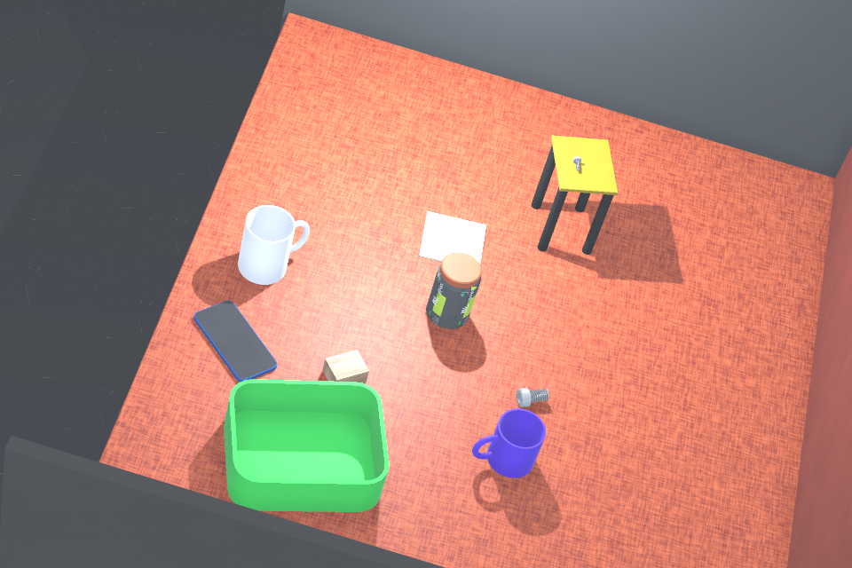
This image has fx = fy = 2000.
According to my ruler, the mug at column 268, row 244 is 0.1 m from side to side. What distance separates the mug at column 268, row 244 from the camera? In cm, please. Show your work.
Physical size = 10.0 cm (your figure)
Edge pixels: (243, 231), (288, 257)
Apparent size = √((288 - 243)² + (257 - 231)²) = 52 px
Distance = focal length · physical size / apparent size = 2000 · 10.0 / 52 = 384.6 cm
